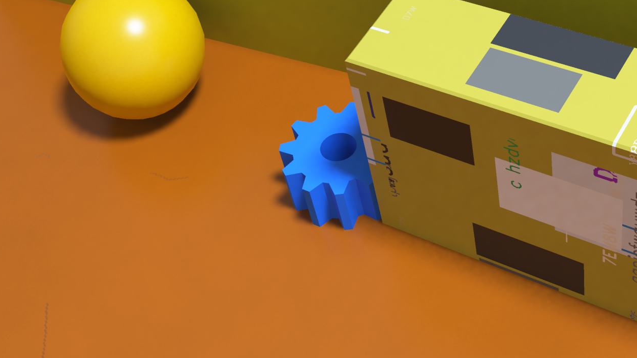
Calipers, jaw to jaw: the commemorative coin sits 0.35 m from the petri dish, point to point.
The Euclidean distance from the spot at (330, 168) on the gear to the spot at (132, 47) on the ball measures 0.089 m.
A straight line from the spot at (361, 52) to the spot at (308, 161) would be 0.071 m long.
